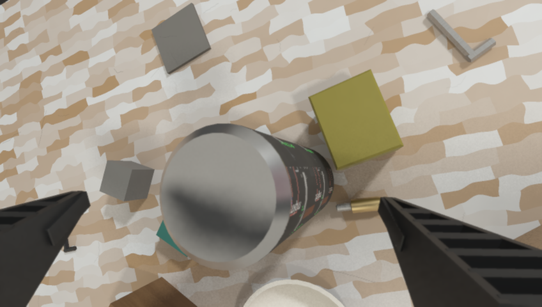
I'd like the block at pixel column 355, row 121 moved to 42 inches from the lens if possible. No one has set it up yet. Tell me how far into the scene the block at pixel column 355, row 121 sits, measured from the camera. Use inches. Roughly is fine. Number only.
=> 7
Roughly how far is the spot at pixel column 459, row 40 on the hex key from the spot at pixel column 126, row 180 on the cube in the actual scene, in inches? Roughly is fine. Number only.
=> 10
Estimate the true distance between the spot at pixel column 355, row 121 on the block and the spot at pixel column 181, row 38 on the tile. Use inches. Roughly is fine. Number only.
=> 7
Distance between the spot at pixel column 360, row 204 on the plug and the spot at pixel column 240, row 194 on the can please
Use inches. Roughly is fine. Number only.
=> 5
